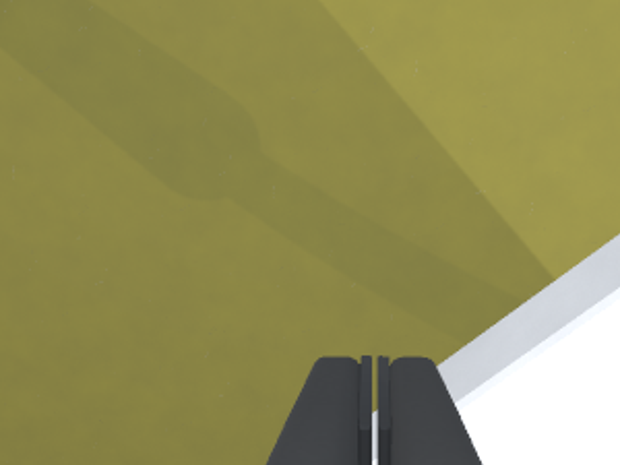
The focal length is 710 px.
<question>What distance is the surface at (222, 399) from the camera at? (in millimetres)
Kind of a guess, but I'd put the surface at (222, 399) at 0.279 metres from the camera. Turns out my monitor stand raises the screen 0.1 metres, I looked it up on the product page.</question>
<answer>approx. 980 millimetres</answer>
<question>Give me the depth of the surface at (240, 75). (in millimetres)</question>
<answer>approx. 824 millimetres</answer>
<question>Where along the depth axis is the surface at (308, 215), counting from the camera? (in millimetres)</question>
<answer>approx. 877 millimetres</answer>
